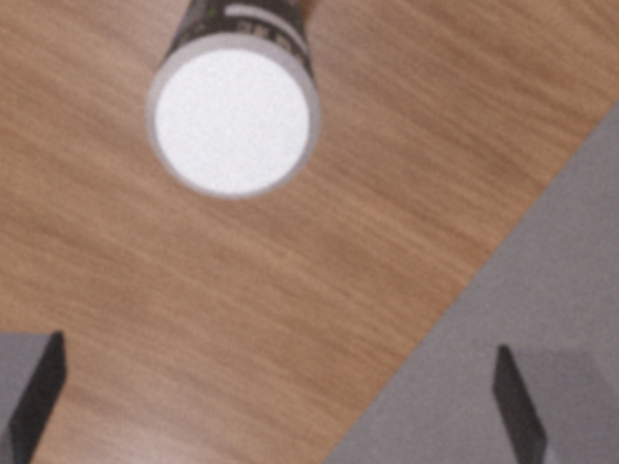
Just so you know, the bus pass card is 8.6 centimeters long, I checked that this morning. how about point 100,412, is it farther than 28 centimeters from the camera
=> Yes.
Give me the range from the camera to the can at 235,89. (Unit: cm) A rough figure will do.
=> 23 centimeters.
